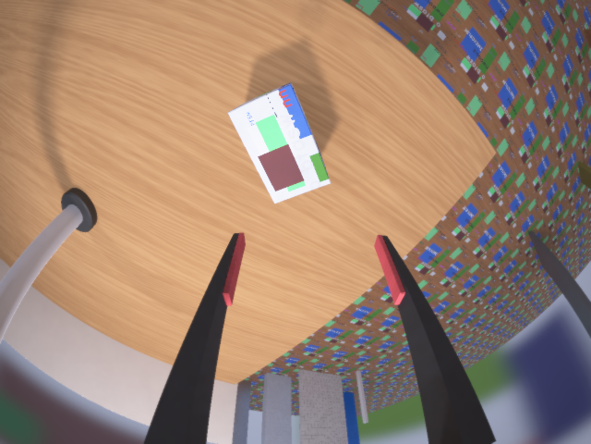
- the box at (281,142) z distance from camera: 205 mm.
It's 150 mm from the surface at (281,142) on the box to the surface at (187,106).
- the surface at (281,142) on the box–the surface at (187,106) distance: 150 mm.
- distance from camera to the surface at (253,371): 695 mm.
